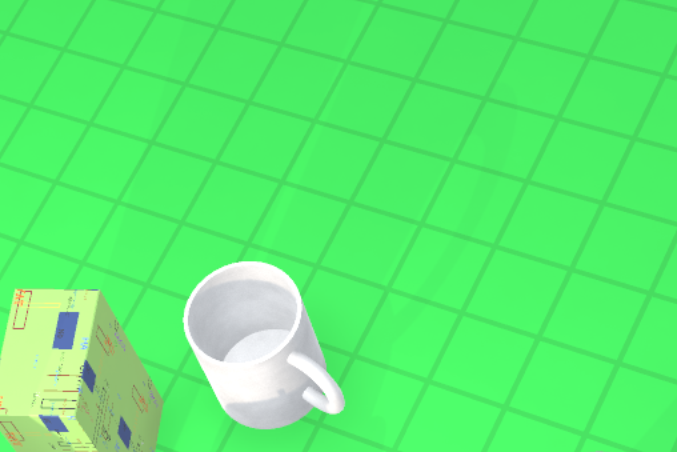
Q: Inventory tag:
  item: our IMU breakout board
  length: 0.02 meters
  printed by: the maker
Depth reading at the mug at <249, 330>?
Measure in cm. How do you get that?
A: Real size ≈ 11.8 cm
Endpoints: (222, 267), (289, 423)
Apparent size = √((289 − 222)² + (423 − 267)²) = 170 px
Focal length ≈ 1840 px
Distance = focal length × real size / apparent size = 1840 × 11.8 / 170 = 127.7 cm
